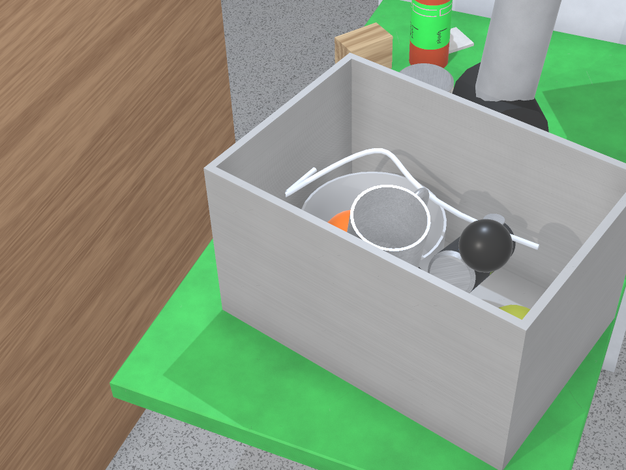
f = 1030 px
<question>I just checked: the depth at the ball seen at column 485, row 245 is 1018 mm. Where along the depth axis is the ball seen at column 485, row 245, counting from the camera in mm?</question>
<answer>1018 mm</answer>
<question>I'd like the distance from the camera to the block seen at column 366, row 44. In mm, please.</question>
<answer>about 1527 mm</answer>
